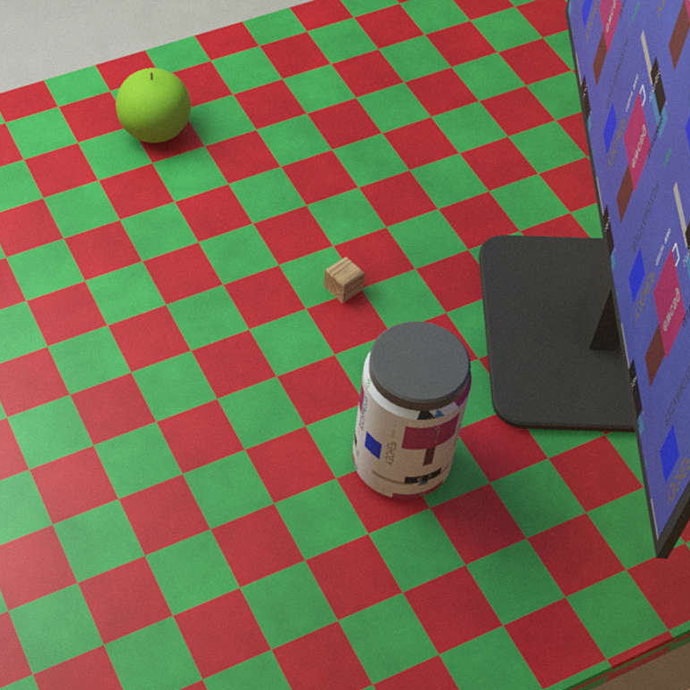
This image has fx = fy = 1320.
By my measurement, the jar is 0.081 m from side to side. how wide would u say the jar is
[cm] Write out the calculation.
Physical size = 8.1 cm (as stated)
Answer: 8.1 cm
